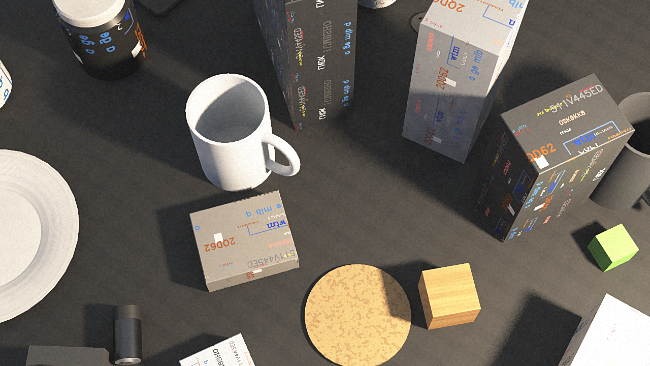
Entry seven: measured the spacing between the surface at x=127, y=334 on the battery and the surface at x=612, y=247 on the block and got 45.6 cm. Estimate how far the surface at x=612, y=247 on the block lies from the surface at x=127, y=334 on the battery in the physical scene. 45.6 cm
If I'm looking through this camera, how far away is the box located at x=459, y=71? 72.6 cm
